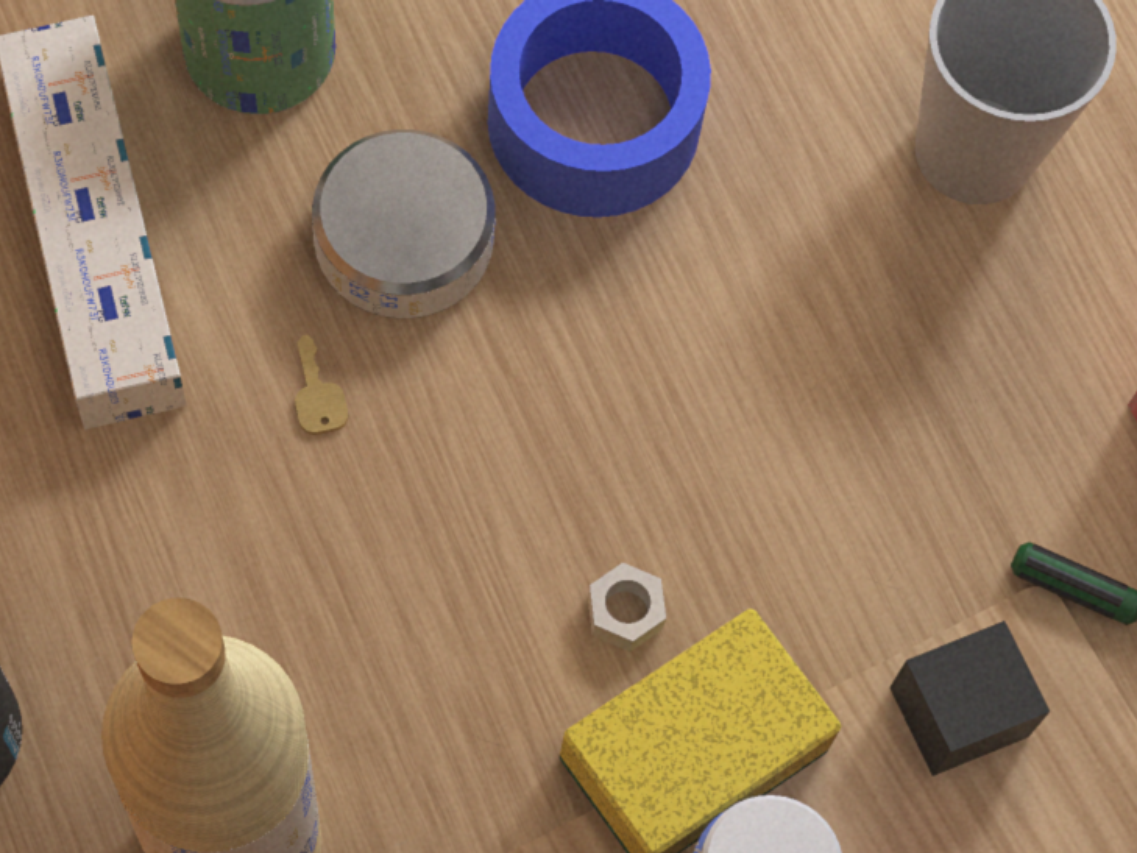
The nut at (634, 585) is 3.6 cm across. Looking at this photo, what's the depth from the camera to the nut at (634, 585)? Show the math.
Physical size = 3.6 cm (as stated)
Edges: (589, 591), (664, 623)
Size in the image = sqrt((664 - 589)^2 + (623 - 591)^2) = 82 px
Focal length: about 2660 px
Depth = focal length * physical size / size in the image = 2660 * 3.6 / 82 = 116.8 cm
